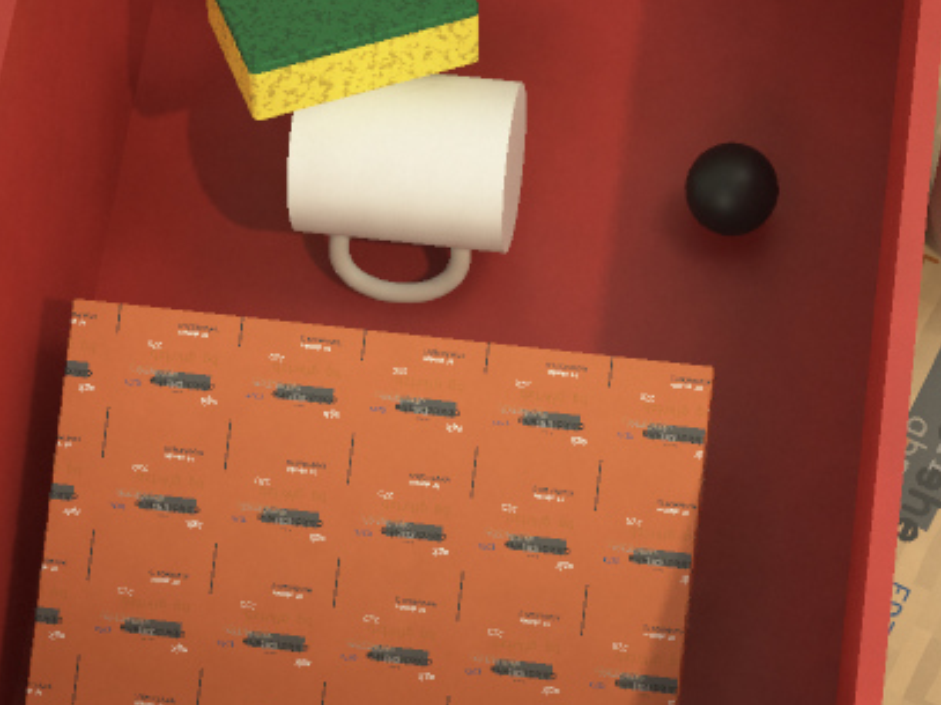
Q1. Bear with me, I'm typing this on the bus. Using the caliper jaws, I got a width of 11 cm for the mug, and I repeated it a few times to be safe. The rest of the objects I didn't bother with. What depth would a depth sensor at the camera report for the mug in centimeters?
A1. 132 cm

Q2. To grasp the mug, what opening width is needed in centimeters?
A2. 11 cm

